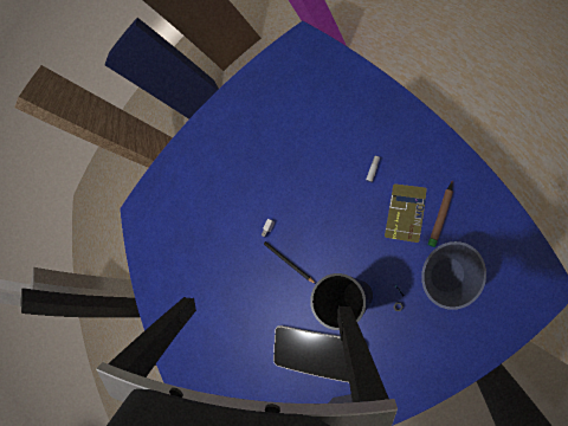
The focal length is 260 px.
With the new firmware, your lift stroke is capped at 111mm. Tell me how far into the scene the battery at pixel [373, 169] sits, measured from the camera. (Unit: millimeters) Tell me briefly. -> Roughly 388mm.
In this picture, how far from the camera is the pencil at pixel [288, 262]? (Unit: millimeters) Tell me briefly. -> Looks like 431mm.
